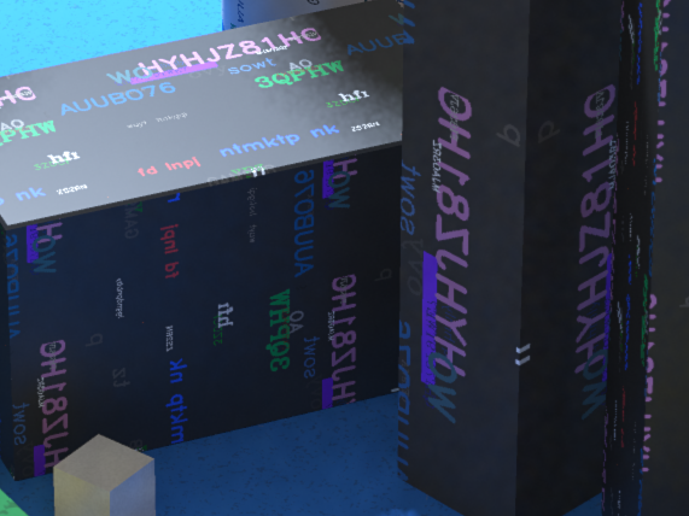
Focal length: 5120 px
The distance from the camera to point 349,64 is 50.7 inches.
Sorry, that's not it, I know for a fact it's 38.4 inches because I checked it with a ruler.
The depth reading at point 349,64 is 38.4 inches.
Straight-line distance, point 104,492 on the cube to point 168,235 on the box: 1.9 inches.
